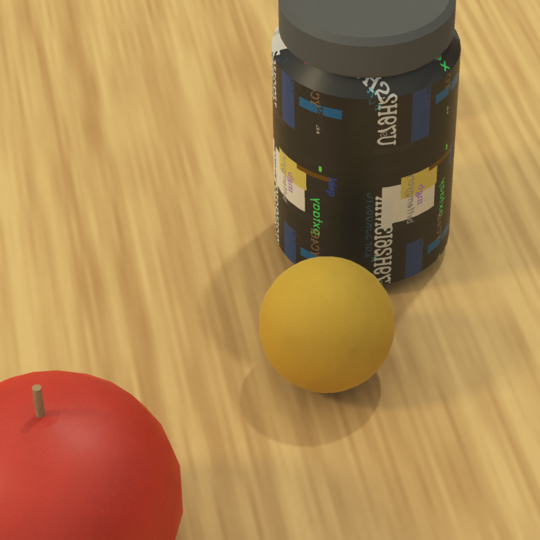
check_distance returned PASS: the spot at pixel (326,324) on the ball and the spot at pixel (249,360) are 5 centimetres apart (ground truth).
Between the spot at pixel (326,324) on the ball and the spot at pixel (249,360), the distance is 5 centimetres.
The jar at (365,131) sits 56 centimetres from the camera.
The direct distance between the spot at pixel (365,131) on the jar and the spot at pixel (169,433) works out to 12 centimetres.
